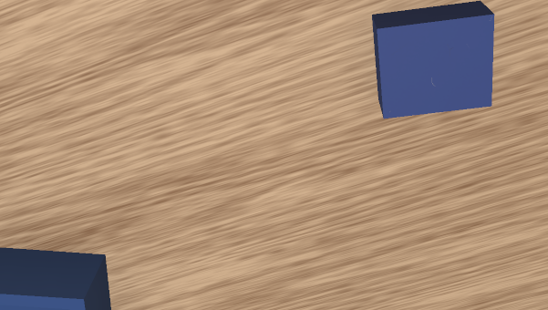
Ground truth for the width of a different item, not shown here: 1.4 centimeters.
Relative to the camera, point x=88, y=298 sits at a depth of 20.2 centimeters.
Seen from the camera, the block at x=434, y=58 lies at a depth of 15.6 centimeters.
